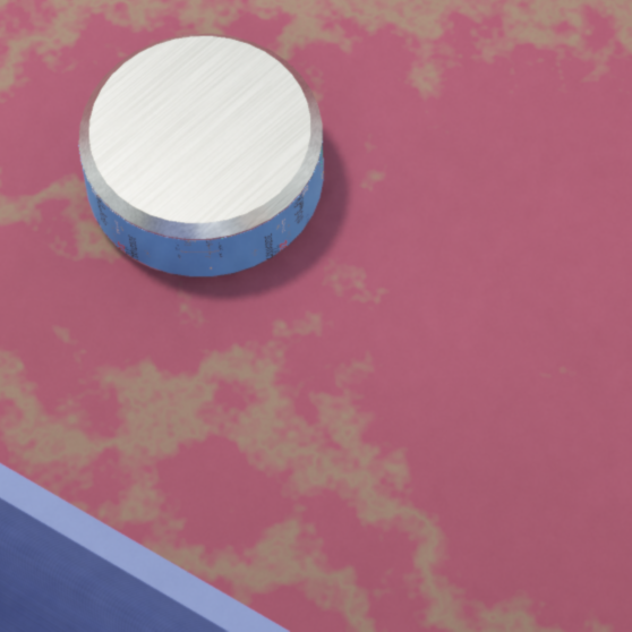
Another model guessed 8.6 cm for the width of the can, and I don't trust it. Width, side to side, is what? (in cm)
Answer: 8.3 cm
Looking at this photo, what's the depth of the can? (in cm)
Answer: 82.3 cm
